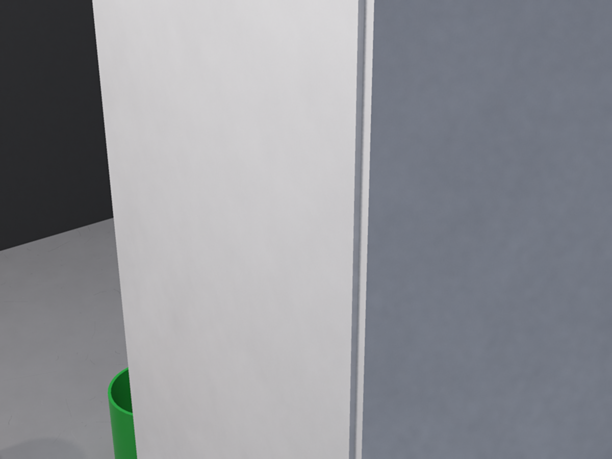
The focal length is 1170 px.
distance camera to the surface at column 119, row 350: 135.8 cm
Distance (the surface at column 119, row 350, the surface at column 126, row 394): 17.8 cm
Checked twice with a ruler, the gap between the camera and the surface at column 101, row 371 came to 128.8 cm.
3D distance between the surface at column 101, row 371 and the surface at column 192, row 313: 50.5 cm
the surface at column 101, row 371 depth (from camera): 128.8 cm
